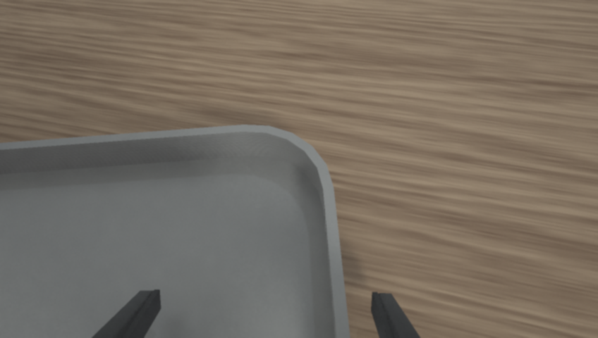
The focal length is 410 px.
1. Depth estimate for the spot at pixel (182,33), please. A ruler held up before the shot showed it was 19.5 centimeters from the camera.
19.5 centimeters
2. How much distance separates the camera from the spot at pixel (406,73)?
16.8 centimeters
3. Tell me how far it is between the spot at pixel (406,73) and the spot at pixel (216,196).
9.3 centimeters
